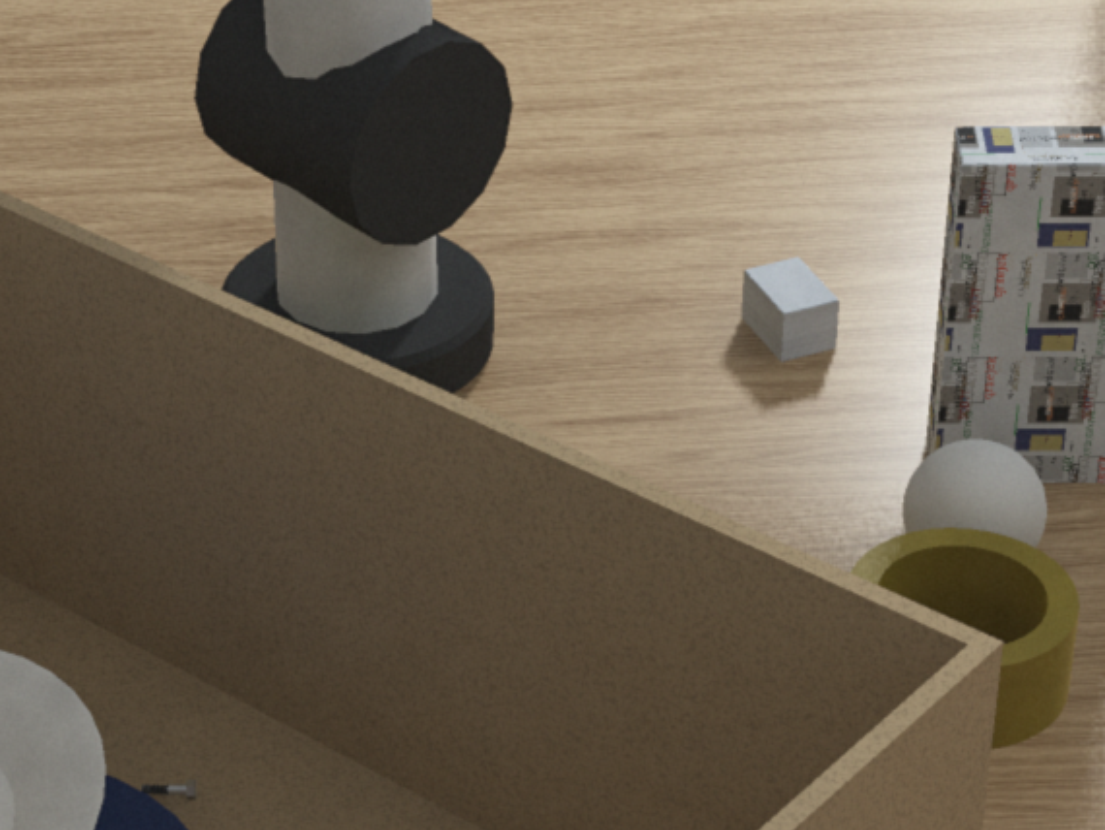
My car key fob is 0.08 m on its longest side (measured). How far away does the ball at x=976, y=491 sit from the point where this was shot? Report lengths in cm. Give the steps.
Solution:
Real size ≈ 6.1 cm
Opposite edges: (911, 482), (1044, 497)
Size in pixels = √((1044 − 911)² + (497 − 482)²) = 134 px
Focal length ≈ 3760 px
Depth = focal length × real size ÷ size in pixels = 3760 × 6.1 ÷ 134 = 171.2 cm
